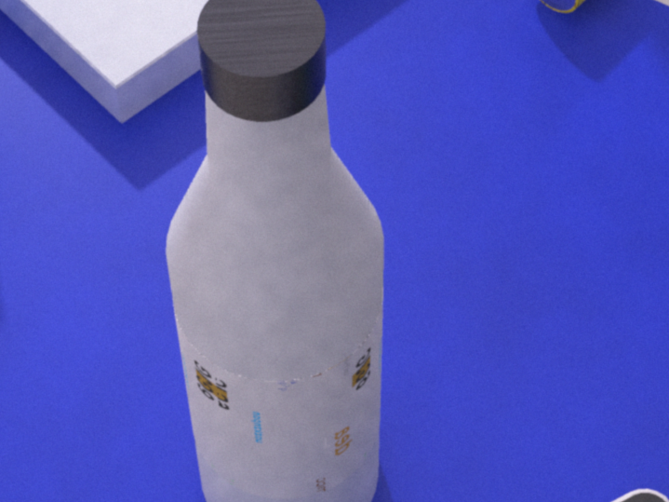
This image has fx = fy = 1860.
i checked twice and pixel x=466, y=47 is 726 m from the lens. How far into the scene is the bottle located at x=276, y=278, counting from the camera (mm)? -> It's about 483 mm away.
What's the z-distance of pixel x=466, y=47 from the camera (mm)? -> I think there's been a mix-up: it looks like 726 mm, not 726 m.
